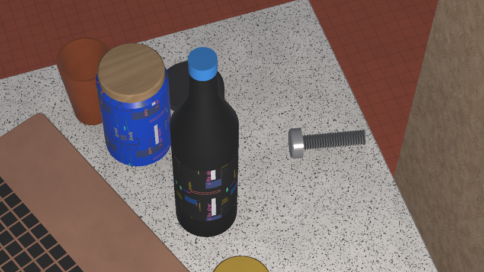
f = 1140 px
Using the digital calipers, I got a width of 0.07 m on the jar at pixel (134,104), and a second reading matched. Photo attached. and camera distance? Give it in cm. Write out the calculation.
Physical size = 7.0 cm, as given
Opposite edges: (100, 107), (169, 102)
Apparent size = √((169 − 100)² + (107 − 102)²) = 69 px
Depth = focal length × physical size ÷ apparent size = 1140 × 7.0 ÷ 69 = 115.7 cm
